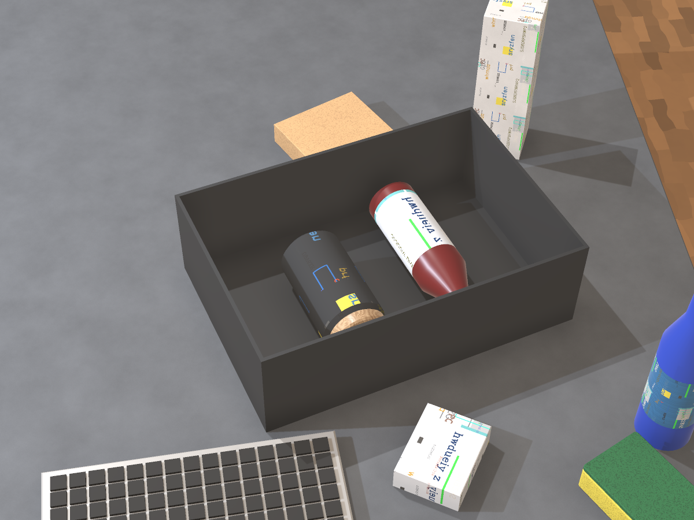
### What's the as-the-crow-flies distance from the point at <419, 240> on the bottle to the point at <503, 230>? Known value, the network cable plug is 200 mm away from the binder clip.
As the crow flies, the point at <419, 240> on the bottle to the point at <503, 230> is 140 mm.

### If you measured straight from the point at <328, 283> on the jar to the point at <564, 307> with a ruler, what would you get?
The segment joining the point at <328, 283> on the jar and the point at <564, 307> has a length of 270 mm.

